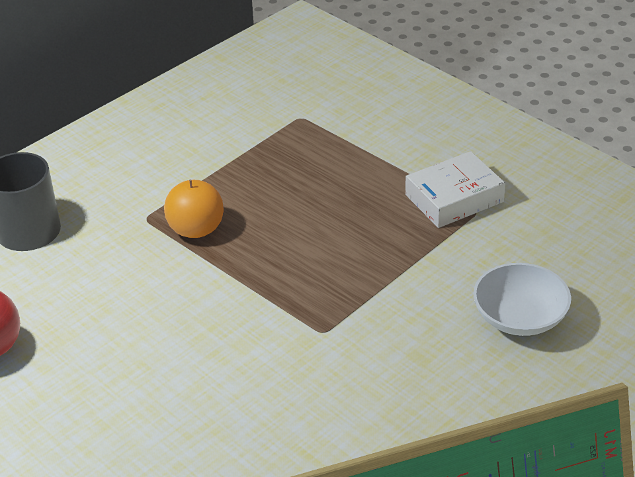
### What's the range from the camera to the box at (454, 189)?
145.8 centimeters

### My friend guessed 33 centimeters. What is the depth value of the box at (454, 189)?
145.8 centimeters

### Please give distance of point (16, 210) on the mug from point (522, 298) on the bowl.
53.9 centimeters

